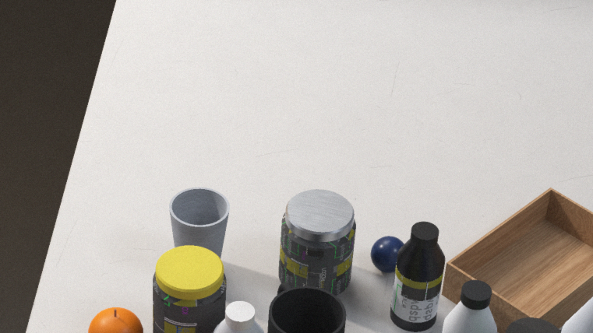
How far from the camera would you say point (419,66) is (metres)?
~2.19 m
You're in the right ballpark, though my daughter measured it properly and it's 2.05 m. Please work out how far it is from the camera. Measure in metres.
2.05 m
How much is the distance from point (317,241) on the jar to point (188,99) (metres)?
~0.39 m
